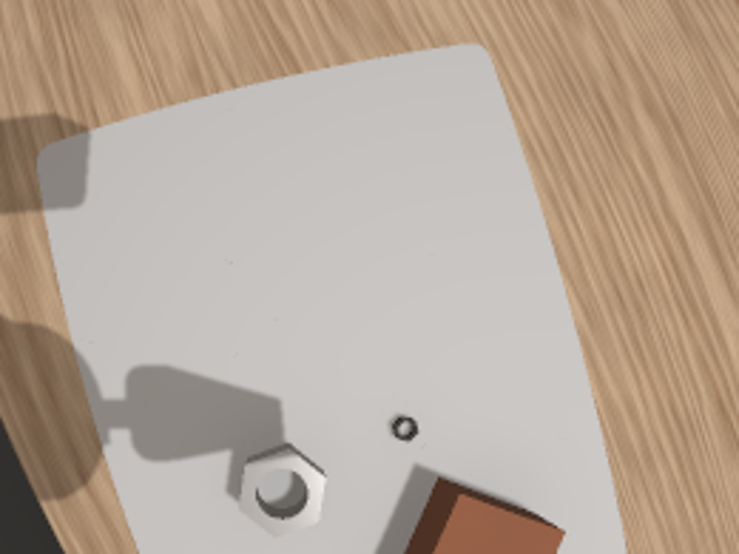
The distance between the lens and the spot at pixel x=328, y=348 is 10.1 in.
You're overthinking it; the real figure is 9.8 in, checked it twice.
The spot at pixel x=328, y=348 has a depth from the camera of 9.8 in.
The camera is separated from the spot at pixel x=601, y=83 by 11.2 in.
